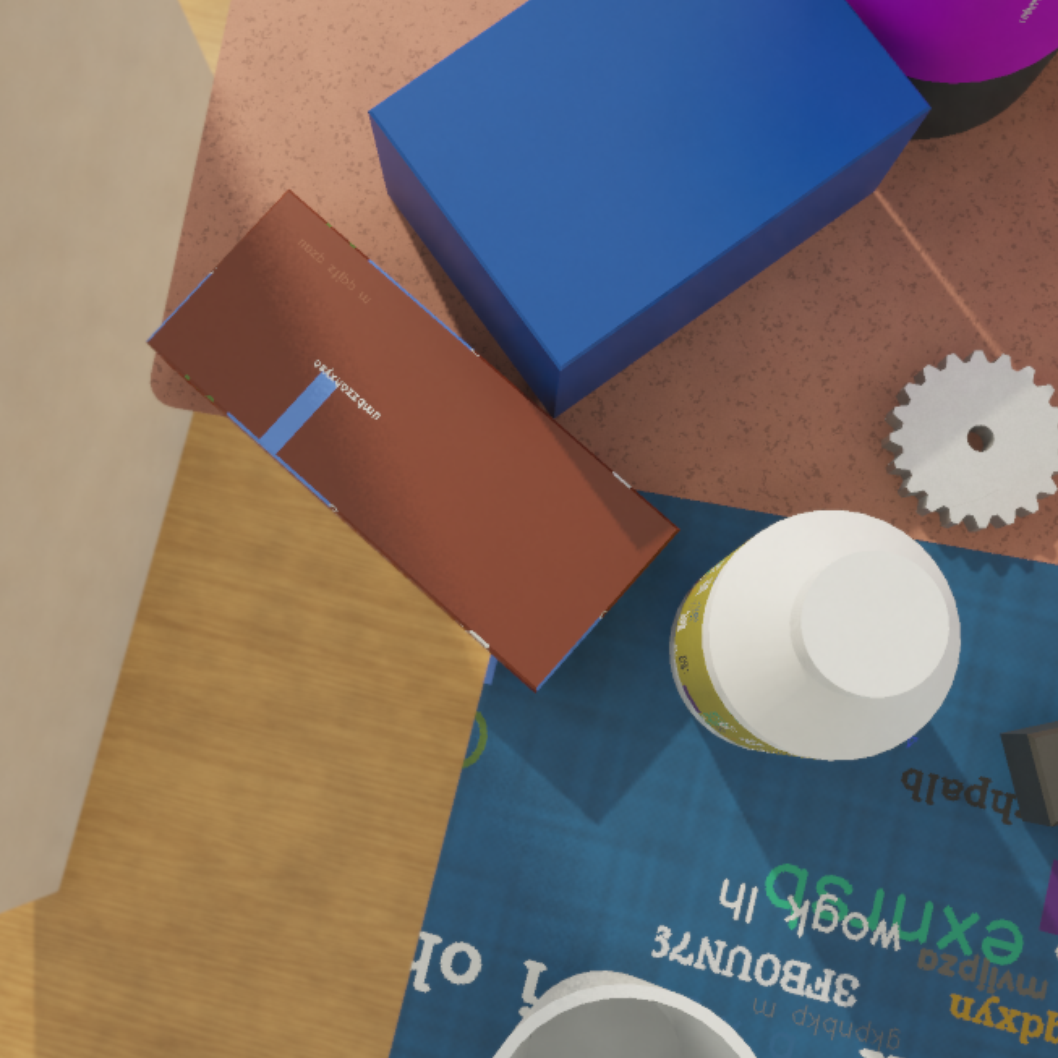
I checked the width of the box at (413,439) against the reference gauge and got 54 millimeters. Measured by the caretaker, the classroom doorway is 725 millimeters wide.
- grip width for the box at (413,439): 54 millimeters.
